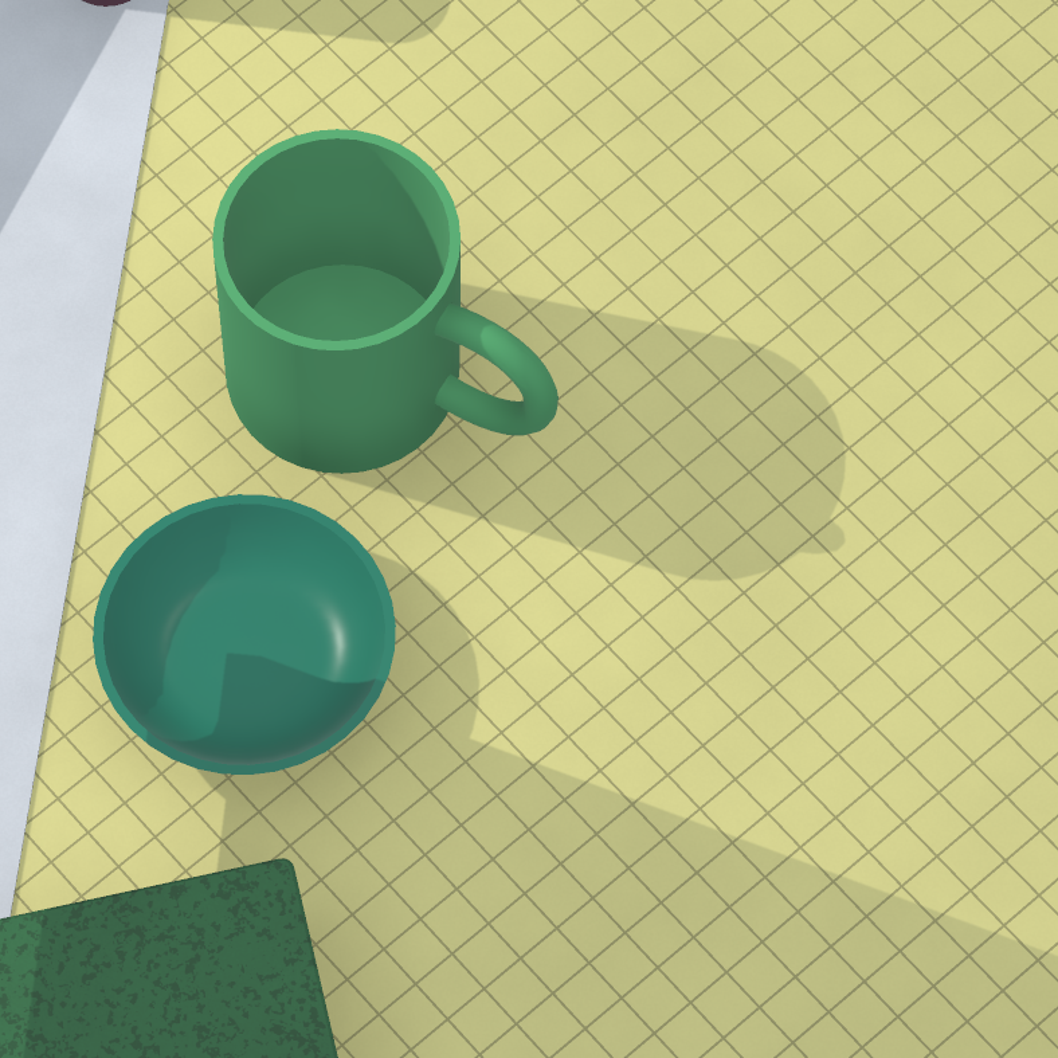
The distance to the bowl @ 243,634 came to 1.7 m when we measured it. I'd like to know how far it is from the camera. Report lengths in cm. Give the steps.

Distance from the camera ~ 170.0 cm (your figure)
So the depth is 170.0 cm.
